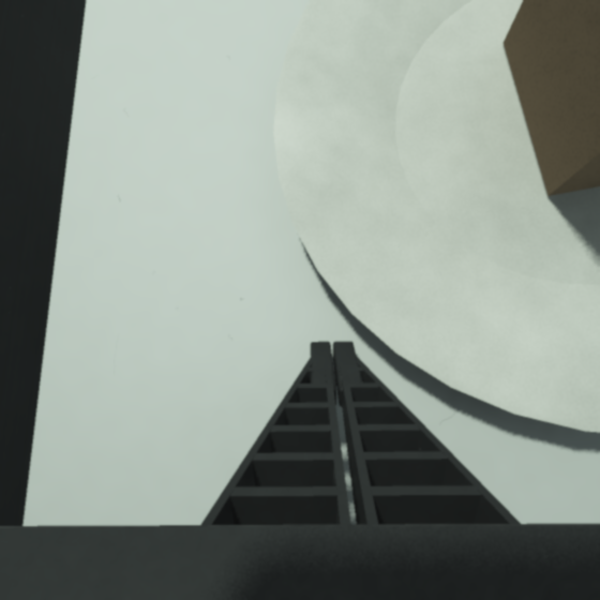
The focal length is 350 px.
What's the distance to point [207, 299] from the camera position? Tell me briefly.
About 173 millimeters from the camera.
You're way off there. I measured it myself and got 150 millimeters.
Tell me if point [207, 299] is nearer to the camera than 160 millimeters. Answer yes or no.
Yes
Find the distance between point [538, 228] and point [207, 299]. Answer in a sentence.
I get 133 millimeters.
